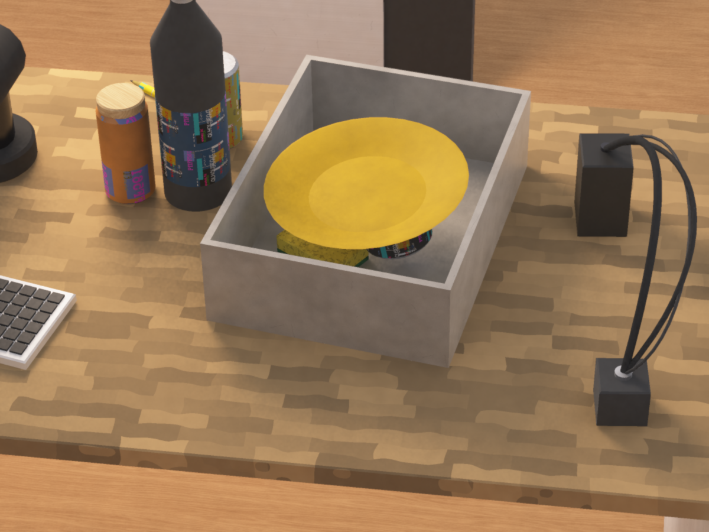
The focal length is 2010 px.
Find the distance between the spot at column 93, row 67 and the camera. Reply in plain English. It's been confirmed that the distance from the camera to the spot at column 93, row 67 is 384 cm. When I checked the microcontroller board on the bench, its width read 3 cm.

The spot at column 93, row 67 has a depth from the camera of 384 cm.

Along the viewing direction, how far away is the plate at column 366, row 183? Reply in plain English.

Relative to the camera, the plate at column 366, row 183 sits at a depth of 222 cm.

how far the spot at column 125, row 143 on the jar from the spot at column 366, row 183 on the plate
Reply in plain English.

A string stretched from the spot at column 125, row 143 on the jar to the spot at column 366, row 183 on the plate would measure 28 cm.

